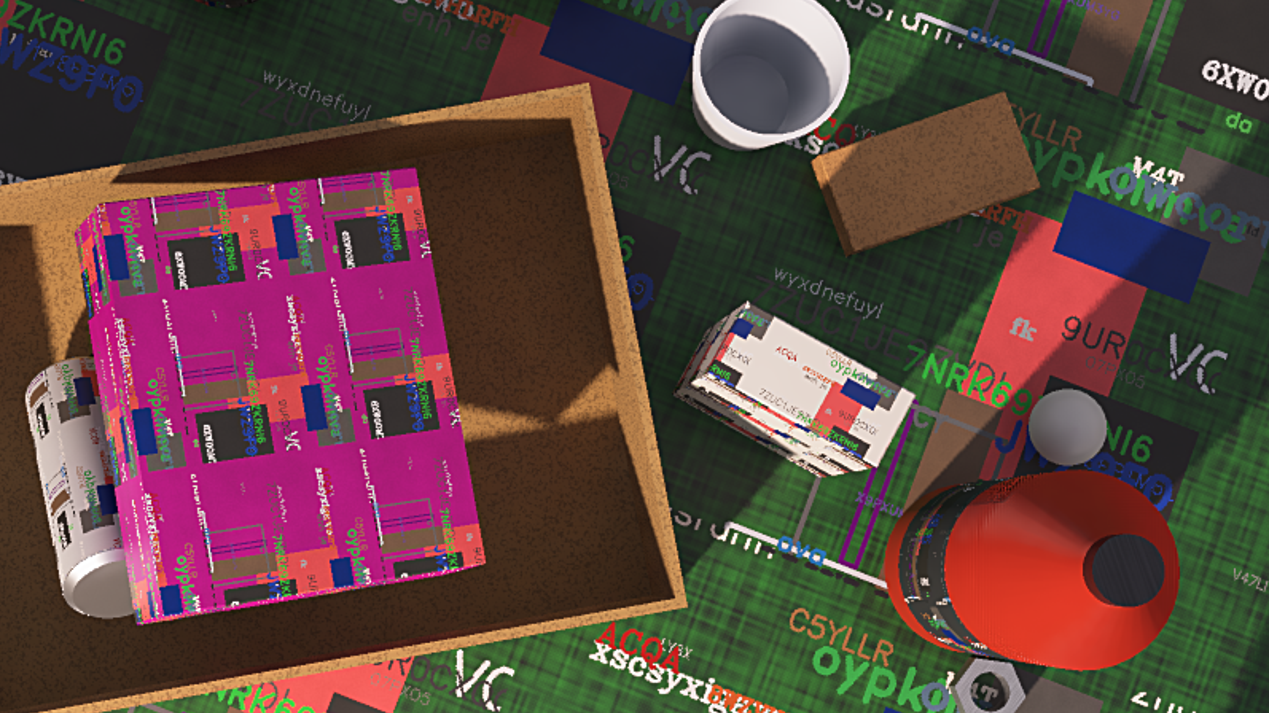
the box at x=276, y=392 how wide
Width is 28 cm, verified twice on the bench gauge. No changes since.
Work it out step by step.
True size = 28.0 cm (from the question)
Answer: 28.0 cm
